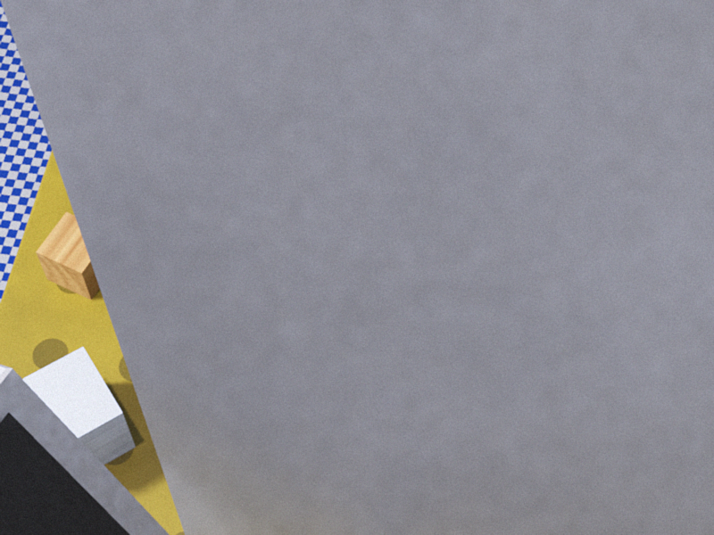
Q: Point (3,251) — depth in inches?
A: Approx. 53.2 inches.
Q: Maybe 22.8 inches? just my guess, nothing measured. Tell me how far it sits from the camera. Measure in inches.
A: Approx. 53.2 inches.
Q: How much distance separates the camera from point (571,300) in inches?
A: Approx. 10.7 inches.
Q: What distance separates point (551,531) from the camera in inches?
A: Approx. 15.8 inches.
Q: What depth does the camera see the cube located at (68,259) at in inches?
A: Approx. 20.7 inches.
